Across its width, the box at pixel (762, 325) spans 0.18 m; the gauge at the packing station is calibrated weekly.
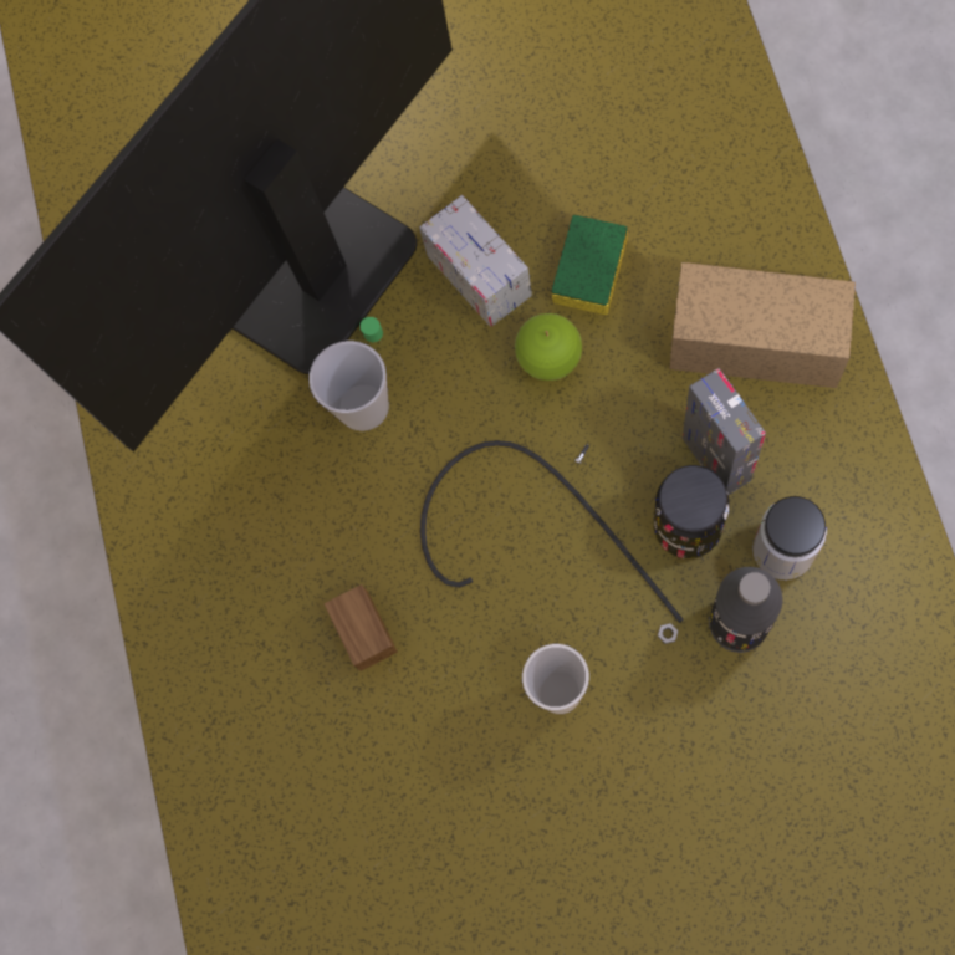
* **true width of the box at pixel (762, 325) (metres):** 0.18
